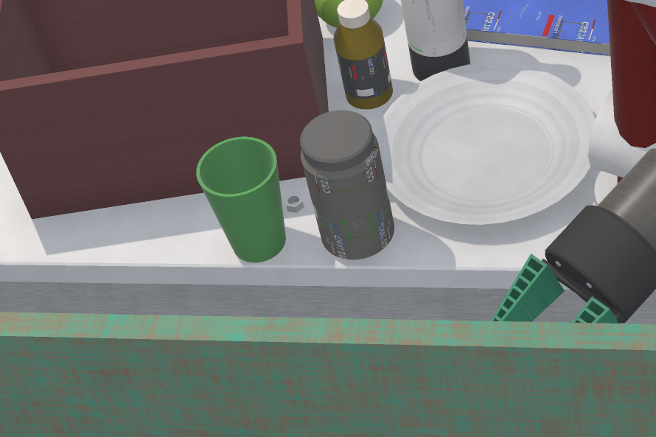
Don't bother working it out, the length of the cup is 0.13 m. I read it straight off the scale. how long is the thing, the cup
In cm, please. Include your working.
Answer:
Real span = 13.0 cm (from the question)
So the length is 13.0 cm.
